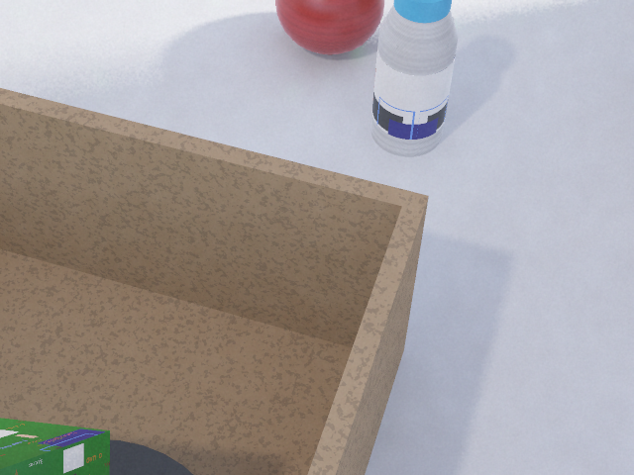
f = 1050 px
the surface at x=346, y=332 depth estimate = 0.517 m
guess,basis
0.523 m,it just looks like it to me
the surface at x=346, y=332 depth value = 0.517 m
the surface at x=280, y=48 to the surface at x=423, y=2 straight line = 0.156 m
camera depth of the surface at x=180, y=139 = 0.452 m
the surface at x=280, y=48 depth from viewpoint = 0.667 m
